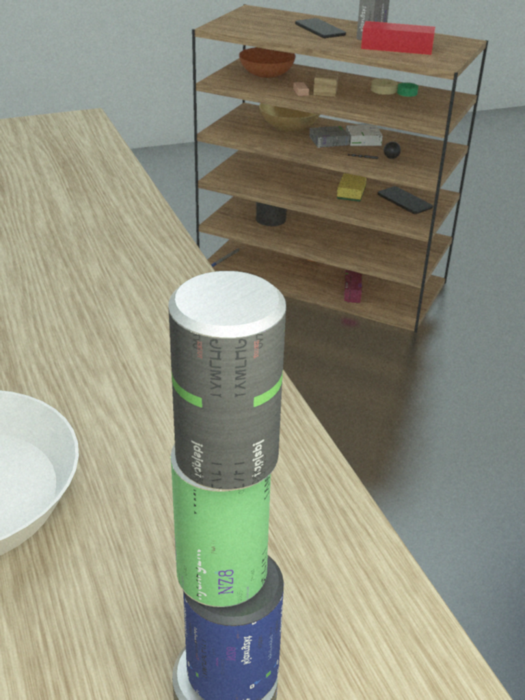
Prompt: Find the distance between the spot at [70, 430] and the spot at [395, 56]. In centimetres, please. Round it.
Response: 137cm

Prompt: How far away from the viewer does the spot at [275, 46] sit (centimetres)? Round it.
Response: 200cm

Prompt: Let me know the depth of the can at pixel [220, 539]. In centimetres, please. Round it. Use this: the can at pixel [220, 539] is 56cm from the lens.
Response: 56cm

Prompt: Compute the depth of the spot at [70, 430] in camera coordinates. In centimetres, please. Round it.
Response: 91cm

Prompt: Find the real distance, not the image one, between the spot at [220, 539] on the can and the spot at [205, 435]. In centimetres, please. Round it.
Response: 10cm

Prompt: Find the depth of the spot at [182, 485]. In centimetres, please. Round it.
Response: 55cm

